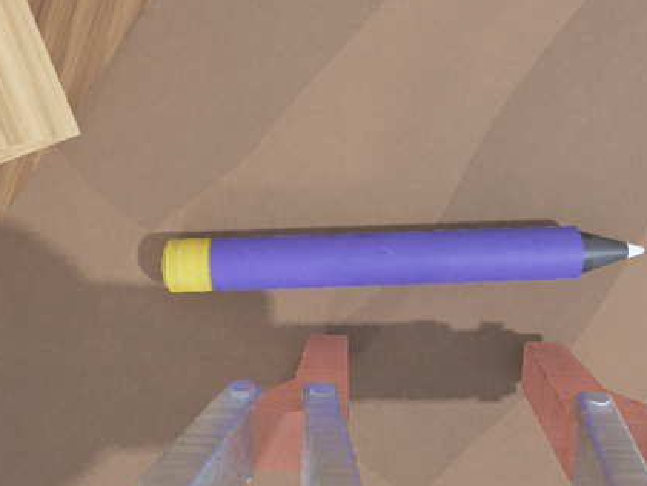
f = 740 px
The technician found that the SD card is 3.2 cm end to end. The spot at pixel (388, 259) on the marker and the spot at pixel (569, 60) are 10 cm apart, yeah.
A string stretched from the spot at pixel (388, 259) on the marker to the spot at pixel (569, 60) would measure 10 cm.
